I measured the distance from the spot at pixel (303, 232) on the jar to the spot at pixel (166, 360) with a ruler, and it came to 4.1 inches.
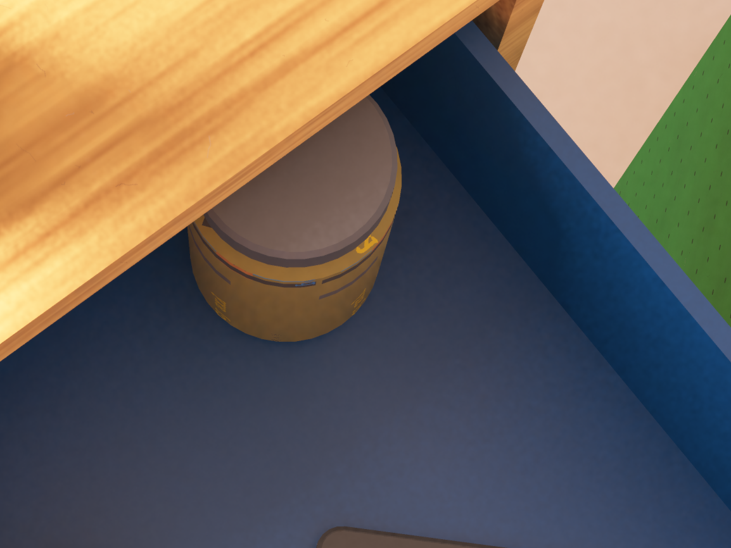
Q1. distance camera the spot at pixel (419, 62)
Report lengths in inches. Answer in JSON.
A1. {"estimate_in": 21.3}

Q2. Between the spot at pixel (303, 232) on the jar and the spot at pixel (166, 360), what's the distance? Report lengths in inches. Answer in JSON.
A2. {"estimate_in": 4.1}

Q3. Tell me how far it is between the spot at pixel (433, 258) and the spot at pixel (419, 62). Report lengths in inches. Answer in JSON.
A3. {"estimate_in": 2.7}

